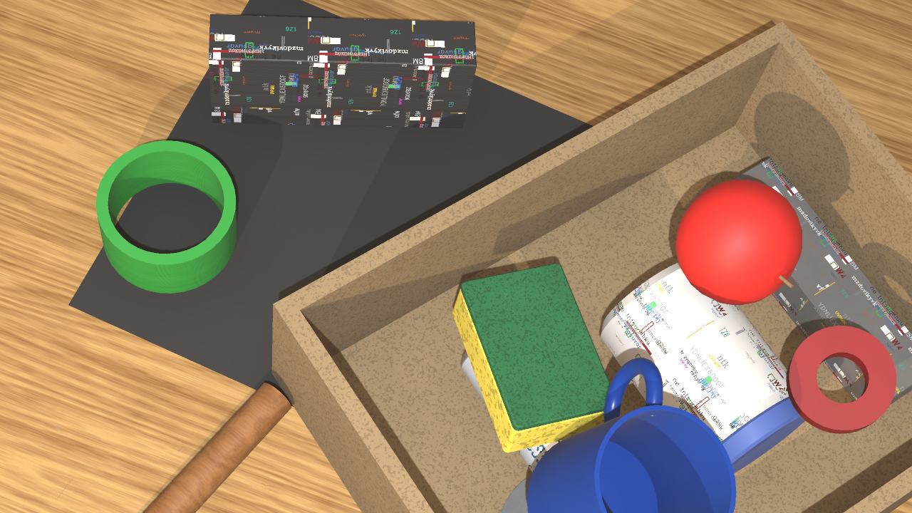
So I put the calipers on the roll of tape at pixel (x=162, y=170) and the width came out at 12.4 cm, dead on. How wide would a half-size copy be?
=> 6.2 cm
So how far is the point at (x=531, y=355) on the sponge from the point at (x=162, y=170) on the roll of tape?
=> 41.3 cm
